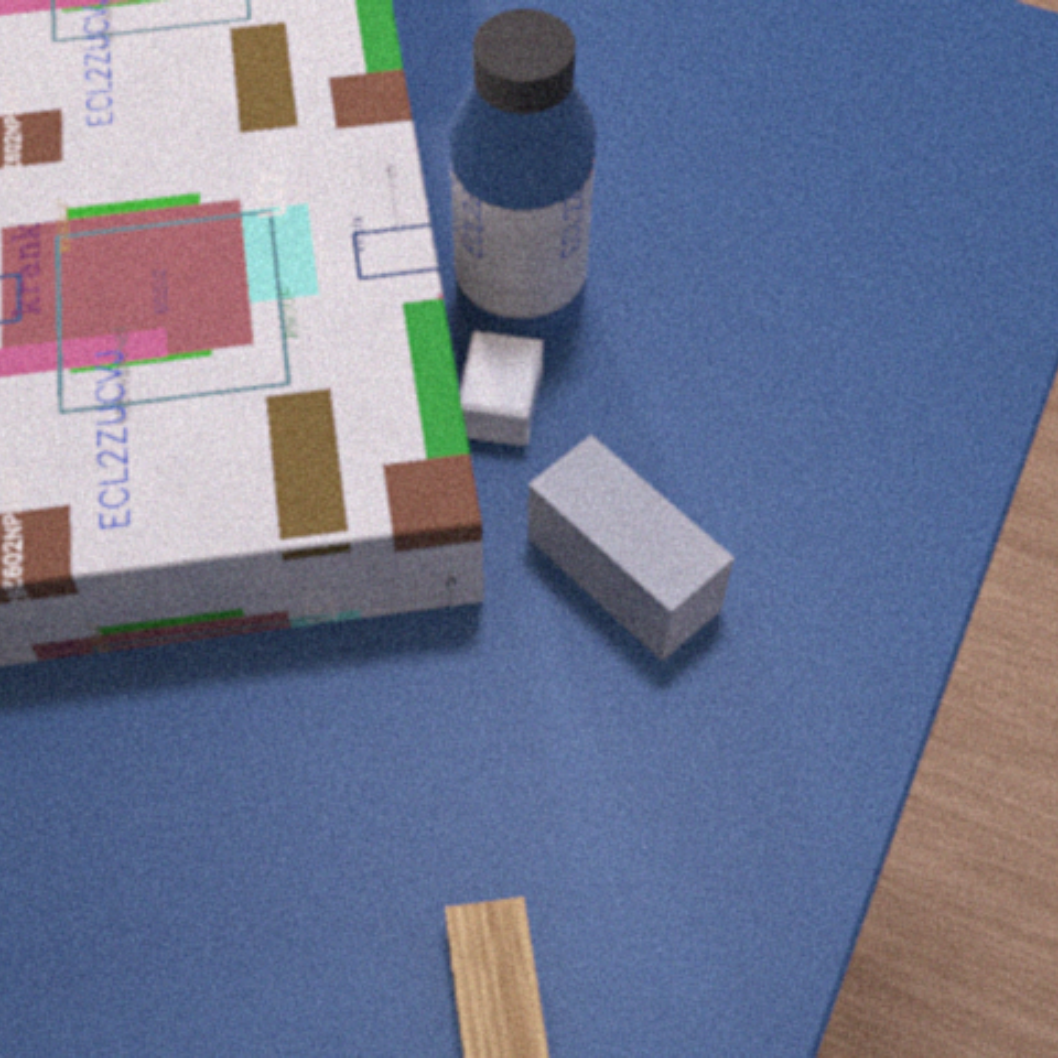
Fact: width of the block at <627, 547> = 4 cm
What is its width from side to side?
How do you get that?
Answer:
Physical size ≈ 4.0 cm (from the question)
There's nothing to calculate: the width is 4.0 cm.
